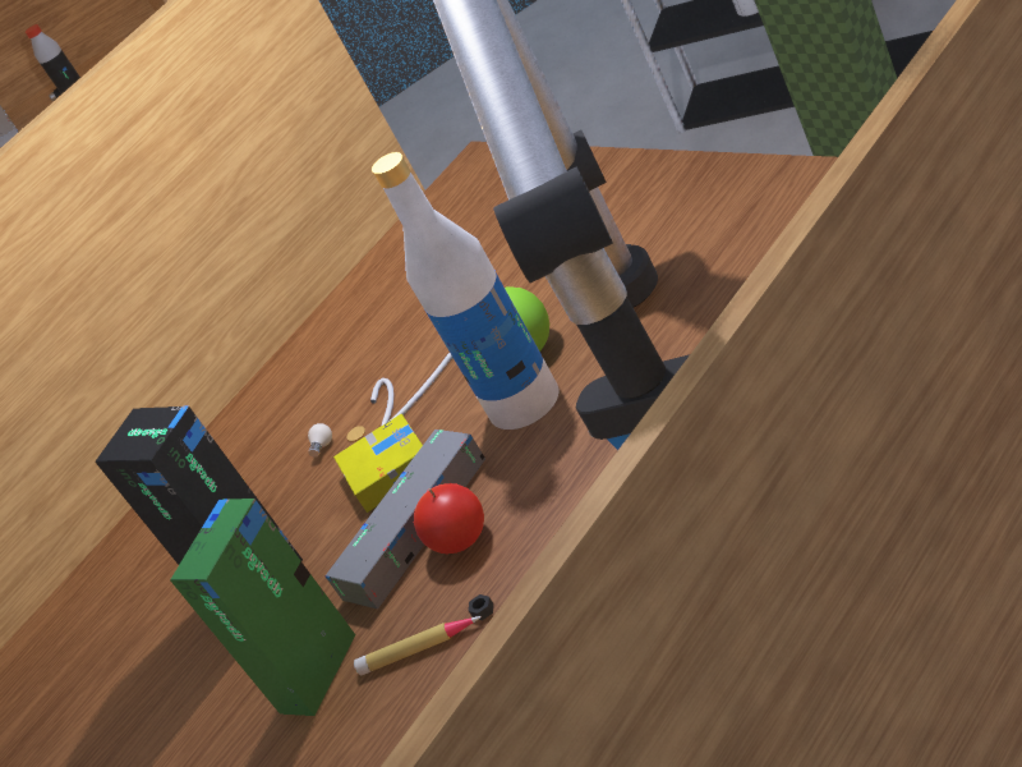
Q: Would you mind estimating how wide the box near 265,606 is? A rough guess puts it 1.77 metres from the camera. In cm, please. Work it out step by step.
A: Distance from the camera: about 136.8 cm
Edge pixels: (223, 643), (309, 572)
Apparent size = sqrt((309 - 223)^2 + (643 - 572)^2) = 112 px
Focal length: about 1600 px
Actual size = distance from the camera * apparent size / focal length = 136.8 * 112 / 1600 = 9.6 cm
